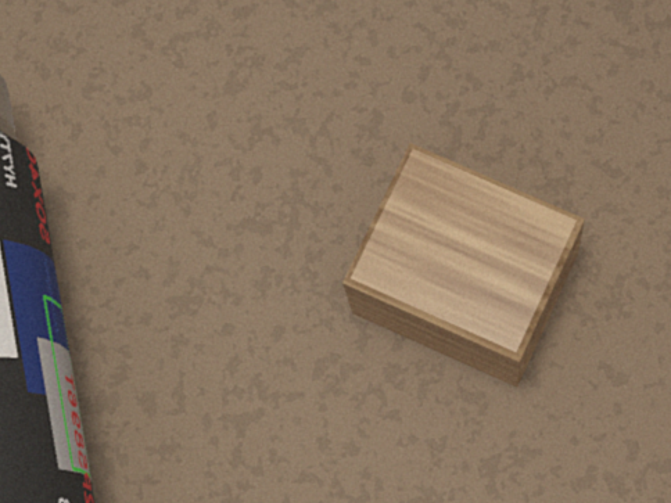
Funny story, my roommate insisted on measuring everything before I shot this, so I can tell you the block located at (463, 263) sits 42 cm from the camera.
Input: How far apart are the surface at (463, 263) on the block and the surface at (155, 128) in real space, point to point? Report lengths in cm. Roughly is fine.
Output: roughly 9 cm
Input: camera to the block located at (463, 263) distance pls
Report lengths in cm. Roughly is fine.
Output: 42 cm
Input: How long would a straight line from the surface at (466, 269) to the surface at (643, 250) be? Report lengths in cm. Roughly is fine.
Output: roughly 5 cm
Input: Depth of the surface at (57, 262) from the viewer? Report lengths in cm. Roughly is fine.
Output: roughly 46 cm
